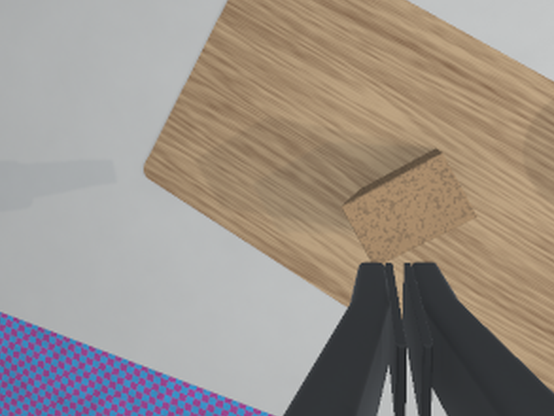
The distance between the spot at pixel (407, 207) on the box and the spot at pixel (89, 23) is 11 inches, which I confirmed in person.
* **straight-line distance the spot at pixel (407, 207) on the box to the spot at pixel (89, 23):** 11 inches
